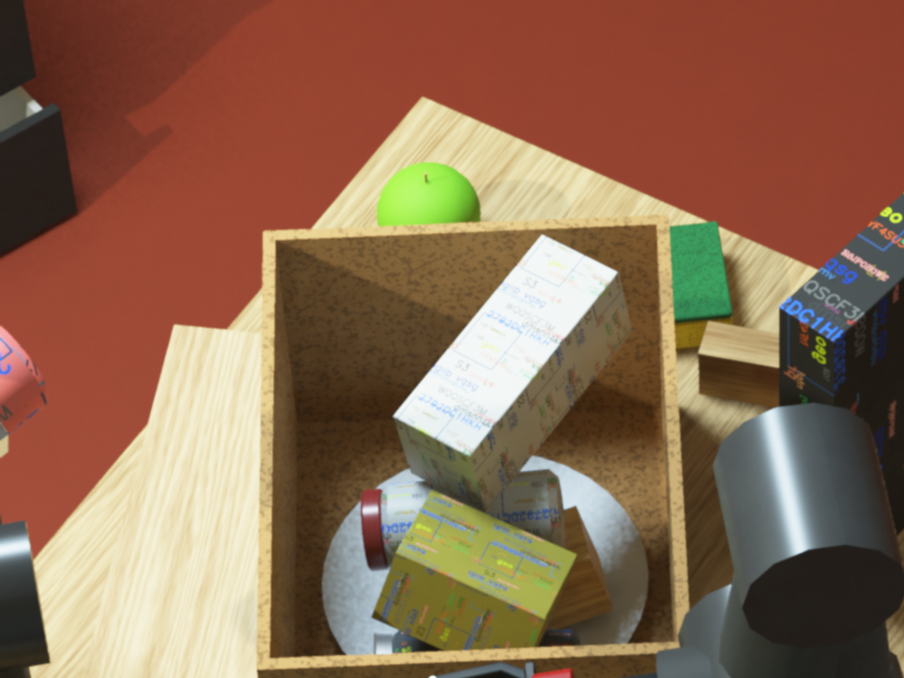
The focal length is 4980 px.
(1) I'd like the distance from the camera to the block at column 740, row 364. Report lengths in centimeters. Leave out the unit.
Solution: 382
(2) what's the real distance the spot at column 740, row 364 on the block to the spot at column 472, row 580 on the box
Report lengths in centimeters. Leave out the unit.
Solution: 41
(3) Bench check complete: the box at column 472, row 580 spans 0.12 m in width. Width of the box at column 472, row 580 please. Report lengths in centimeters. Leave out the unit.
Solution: 12
